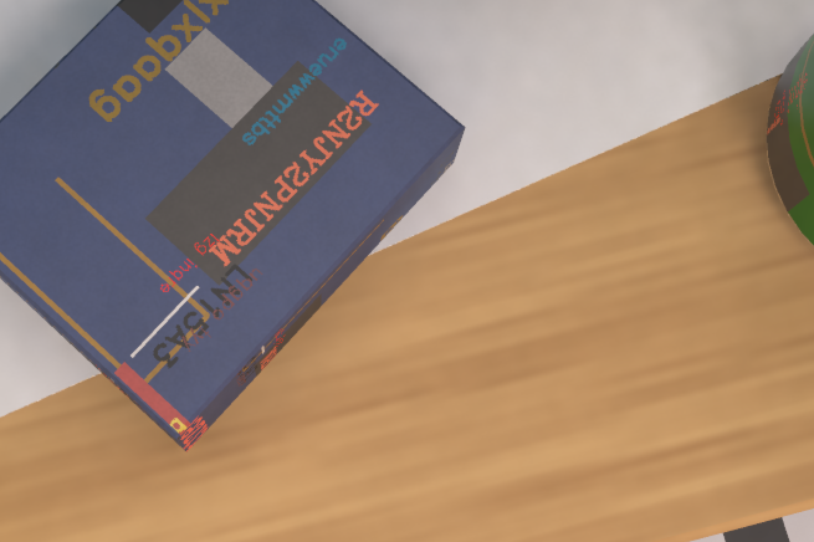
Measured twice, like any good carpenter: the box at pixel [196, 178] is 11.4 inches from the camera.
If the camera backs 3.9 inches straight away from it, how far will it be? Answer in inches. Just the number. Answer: 15.3
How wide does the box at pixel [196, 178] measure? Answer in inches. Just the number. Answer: 3.3
